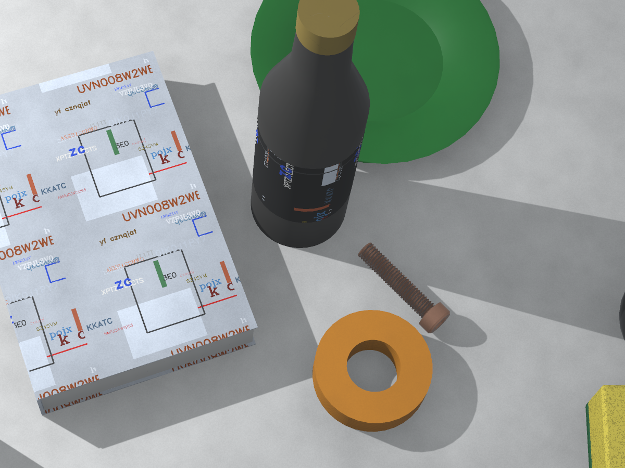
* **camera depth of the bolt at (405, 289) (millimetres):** 900
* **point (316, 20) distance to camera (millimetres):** 716
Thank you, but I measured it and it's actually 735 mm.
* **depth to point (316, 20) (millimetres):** 735
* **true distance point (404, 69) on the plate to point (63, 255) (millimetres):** 263
